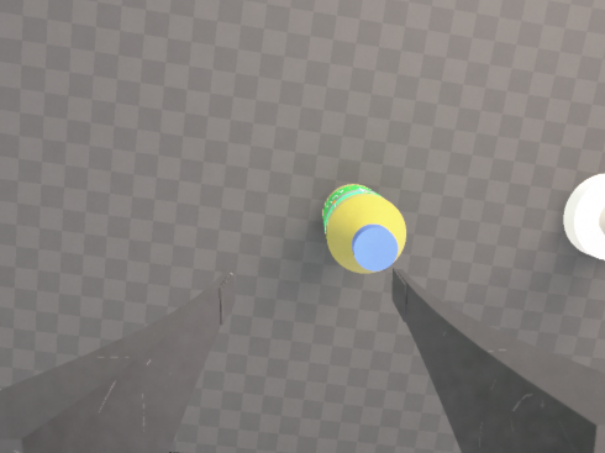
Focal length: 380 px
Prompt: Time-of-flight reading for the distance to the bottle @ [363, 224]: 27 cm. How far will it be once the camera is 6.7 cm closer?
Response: Going by the figure you gave, it's 20.3 cm.

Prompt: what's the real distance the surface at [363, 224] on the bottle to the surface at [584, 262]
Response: I get 29.8 cm.

